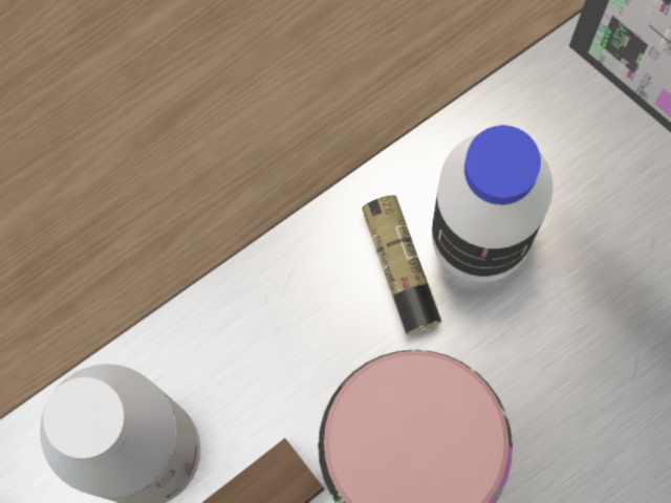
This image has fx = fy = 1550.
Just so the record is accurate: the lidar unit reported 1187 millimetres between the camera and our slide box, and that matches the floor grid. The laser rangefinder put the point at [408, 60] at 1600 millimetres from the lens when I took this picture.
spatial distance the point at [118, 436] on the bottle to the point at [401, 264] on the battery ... 196 millimetres
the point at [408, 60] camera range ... 1600 millimetres
